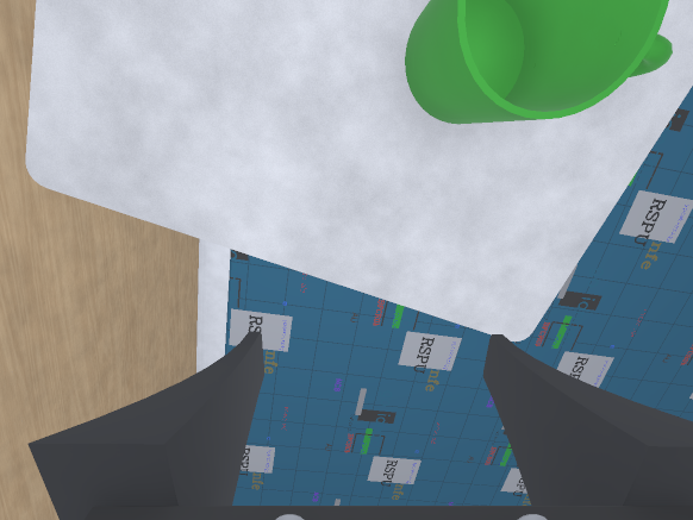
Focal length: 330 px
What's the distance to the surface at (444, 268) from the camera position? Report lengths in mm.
277 millimetres.
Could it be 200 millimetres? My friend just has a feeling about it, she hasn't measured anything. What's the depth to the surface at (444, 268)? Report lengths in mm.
277 millimetres.
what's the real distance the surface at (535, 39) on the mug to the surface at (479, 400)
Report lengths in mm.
306 millimetres.
